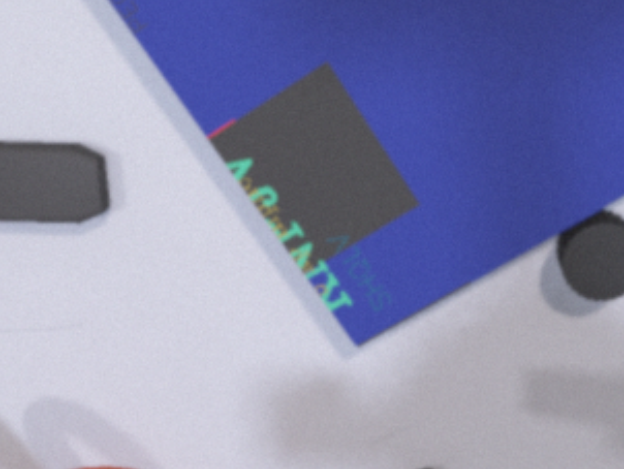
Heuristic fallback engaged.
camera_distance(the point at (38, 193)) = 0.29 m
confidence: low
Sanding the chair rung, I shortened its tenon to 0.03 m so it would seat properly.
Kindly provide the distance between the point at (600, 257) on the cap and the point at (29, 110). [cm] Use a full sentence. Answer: A string stretched from the point at (600, 257) on the cap to the point at (29, 110) would measure 14.7 centimetres.
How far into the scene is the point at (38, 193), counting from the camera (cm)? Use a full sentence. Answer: Along the camera's viewing axis, the point at (38, 193) is 23.4 centimetres out.
